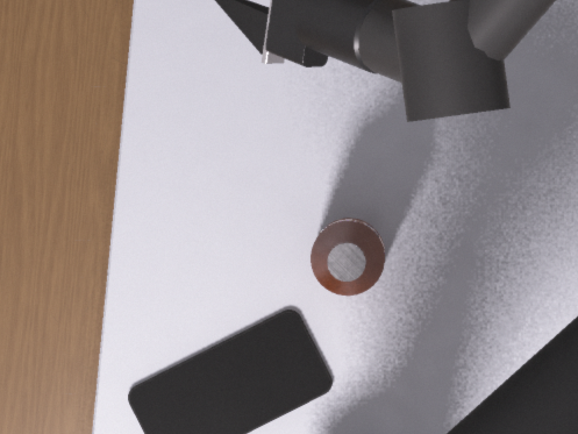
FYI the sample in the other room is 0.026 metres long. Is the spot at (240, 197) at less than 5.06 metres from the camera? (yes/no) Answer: Yes
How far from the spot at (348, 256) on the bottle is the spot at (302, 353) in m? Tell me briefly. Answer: Roughly 0.24 metres in a straight line.
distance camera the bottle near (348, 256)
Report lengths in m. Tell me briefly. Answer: I'd estimate 3.26 metres.
